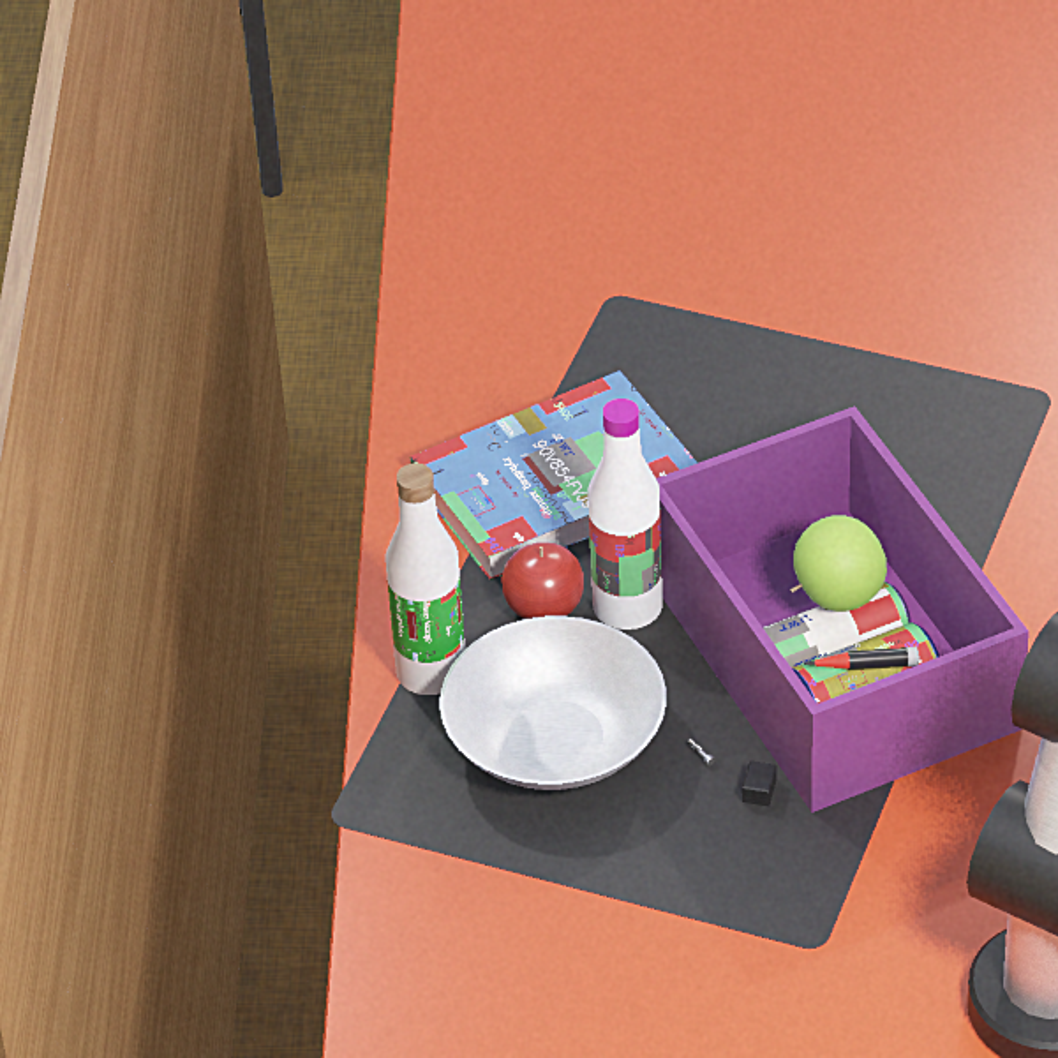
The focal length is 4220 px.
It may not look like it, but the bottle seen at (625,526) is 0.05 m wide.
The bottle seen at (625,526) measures 0.05 m across.
